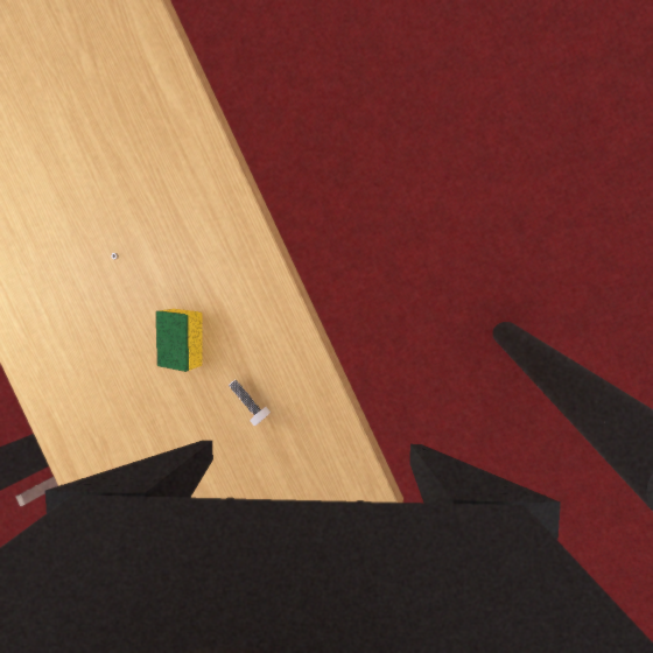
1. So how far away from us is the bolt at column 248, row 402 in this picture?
47.3 centimeters
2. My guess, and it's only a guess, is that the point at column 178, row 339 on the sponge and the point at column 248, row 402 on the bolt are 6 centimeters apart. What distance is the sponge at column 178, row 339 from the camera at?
47.4 centimeters
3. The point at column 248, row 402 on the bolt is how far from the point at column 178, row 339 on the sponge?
13.9 centimeters
